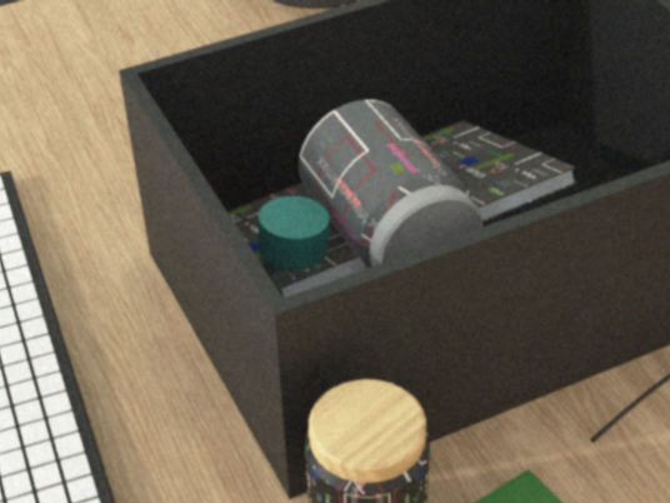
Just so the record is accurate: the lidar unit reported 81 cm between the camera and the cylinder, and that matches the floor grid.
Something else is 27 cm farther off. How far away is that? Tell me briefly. Going by the figure you gave, it's 108 cm.
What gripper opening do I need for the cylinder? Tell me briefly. 4.3 cm
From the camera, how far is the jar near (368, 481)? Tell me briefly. That's 71.9 cm.
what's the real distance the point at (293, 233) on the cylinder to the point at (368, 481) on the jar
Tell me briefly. Straight line: 17.4 cm.
